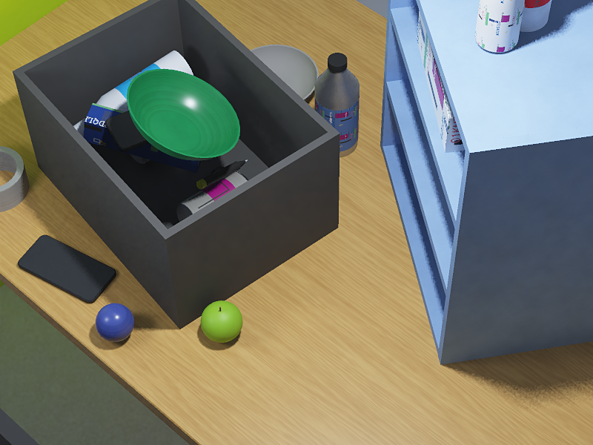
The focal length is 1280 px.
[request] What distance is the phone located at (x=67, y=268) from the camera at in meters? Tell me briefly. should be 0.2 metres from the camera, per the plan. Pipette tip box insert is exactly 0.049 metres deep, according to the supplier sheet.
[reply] The phone located at (x=67, y=268) sits about 1.94 metres away.
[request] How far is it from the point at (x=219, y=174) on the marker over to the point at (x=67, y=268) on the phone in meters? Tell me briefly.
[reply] 0.27 metres or so.
